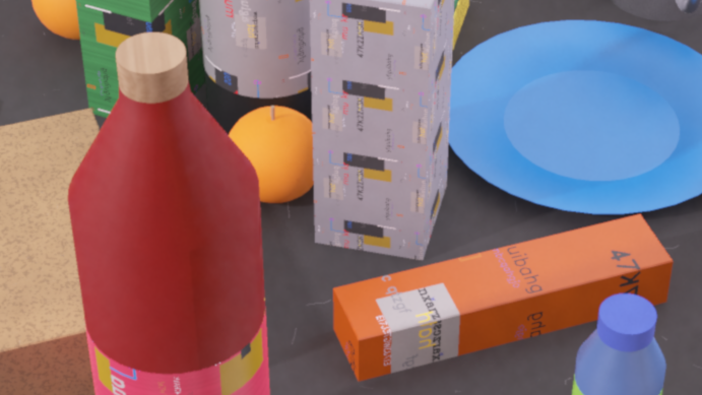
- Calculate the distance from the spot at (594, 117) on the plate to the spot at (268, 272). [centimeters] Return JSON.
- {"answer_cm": 27}
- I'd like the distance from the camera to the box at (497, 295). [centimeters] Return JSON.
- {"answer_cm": 105}
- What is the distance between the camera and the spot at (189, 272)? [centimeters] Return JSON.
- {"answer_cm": 81}
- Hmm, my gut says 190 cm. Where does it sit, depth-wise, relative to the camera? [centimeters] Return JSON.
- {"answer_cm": 81}
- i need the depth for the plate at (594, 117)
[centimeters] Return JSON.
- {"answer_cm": 123}
